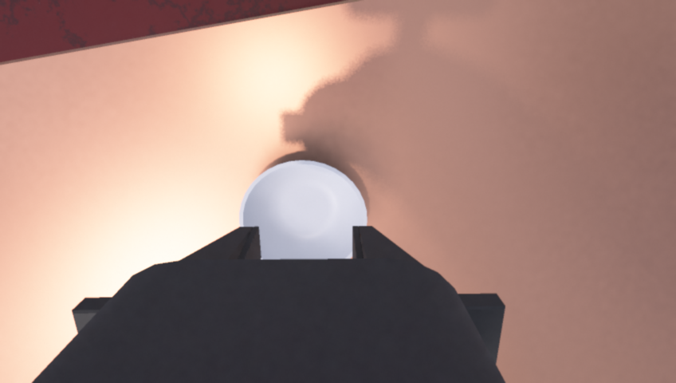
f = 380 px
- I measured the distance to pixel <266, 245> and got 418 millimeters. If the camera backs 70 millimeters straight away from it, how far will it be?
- 488 millimeters
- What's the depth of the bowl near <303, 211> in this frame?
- ~426 millimeters
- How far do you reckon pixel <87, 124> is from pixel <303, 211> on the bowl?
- ~237 millimeters
